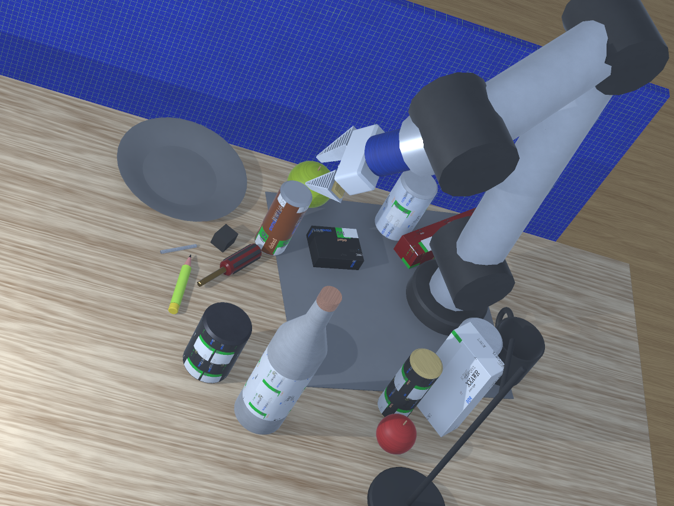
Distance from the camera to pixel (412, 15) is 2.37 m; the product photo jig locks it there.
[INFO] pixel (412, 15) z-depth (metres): 2.37
